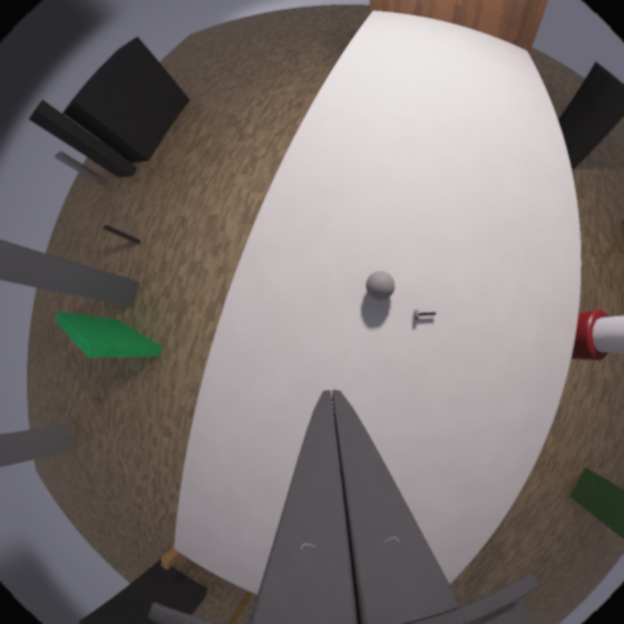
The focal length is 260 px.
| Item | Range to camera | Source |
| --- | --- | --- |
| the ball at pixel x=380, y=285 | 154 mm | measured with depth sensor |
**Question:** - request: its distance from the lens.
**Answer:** 154 mm

